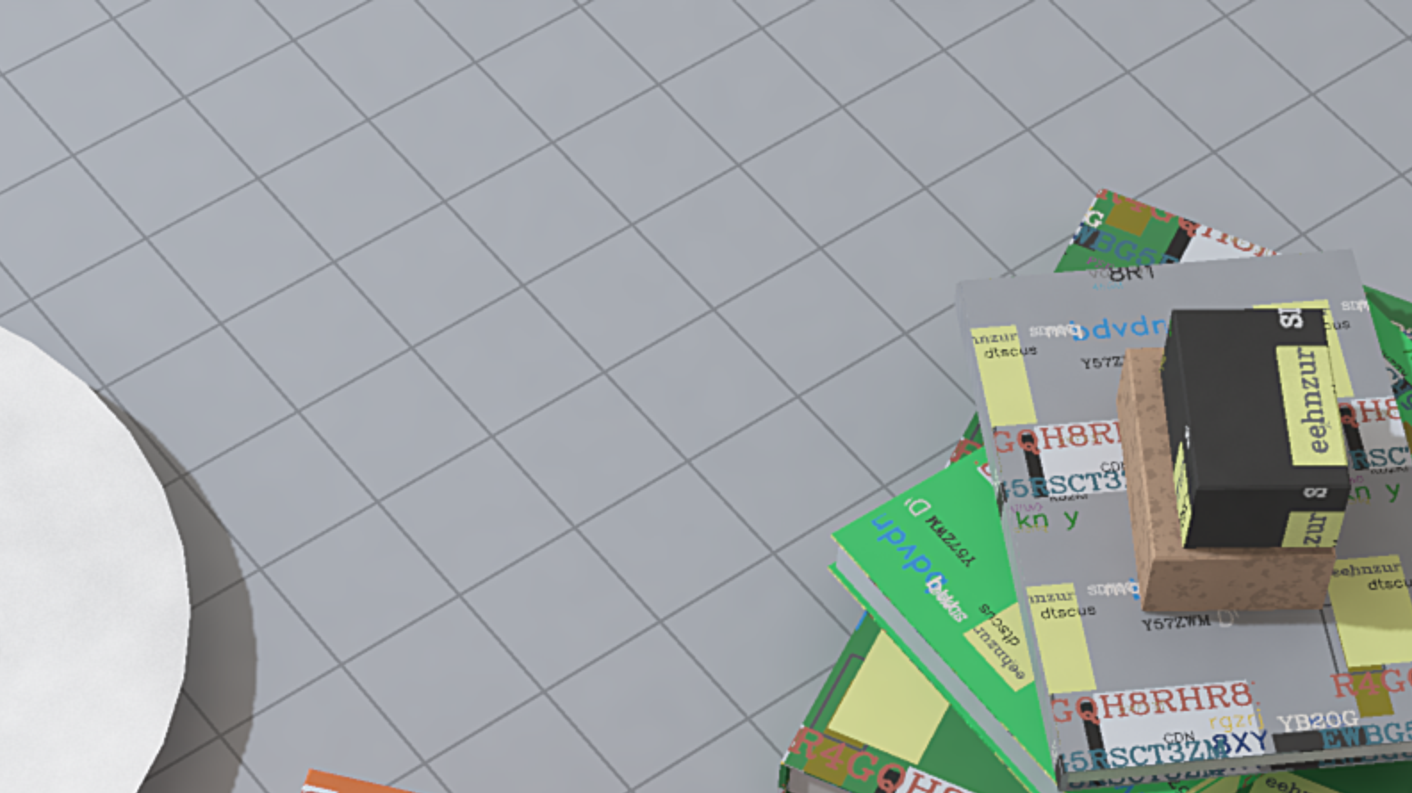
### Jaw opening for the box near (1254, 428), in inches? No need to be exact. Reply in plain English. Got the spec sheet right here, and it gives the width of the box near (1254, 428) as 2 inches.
Measured across, the box near (1254, 428) comes to 2 inches.

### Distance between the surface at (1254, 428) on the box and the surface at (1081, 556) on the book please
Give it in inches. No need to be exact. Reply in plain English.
The 3D distance between the surface at (1254, 428) on the box and the surface at (1081, 556) on the book comes to 3 inches.

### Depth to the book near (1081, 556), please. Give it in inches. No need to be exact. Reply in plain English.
Along the camera's viewing axis, the book near (1081, 556) is 51 inches out.

